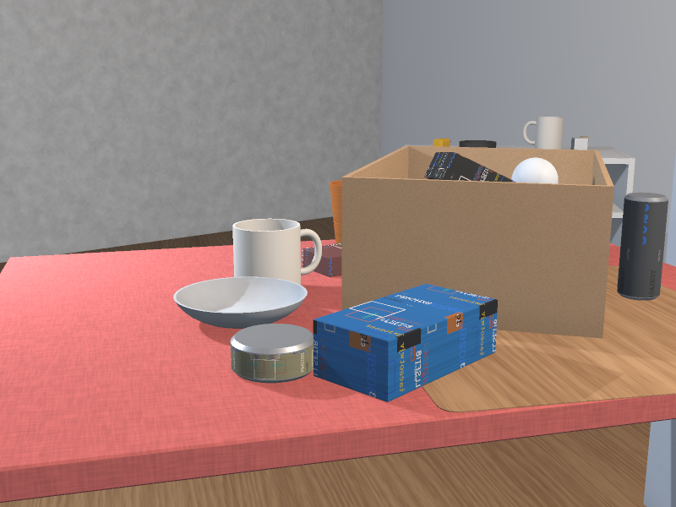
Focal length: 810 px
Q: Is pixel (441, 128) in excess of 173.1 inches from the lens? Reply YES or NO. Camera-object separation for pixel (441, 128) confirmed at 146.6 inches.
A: NO
